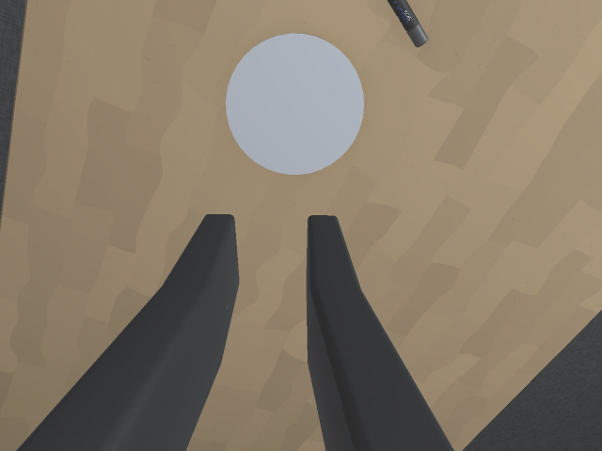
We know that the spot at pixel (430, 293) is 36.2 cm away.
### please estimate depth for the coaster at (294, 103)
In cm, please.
27.5 cm

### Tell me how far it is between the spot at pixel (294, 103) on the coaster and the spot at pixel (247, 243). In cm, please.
12.1 cm

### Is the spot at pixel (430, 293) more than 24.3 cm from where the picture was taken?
yes

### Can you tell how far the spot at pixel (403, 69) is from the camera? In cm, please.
27.1 cm

